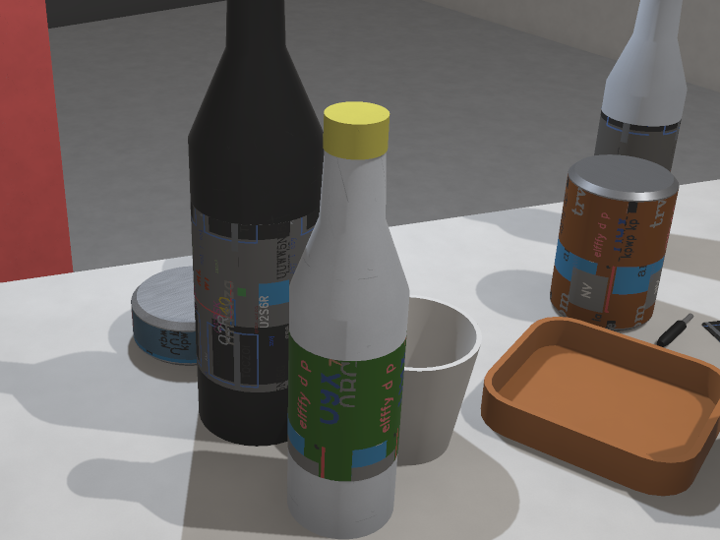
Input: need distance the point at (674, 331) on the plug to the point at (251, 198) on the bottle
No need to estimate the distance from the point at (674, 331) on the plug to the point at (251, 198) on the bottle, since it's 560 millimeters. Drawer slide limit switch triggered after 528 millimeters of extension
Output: 560 millimeters, going by the figure you gave.
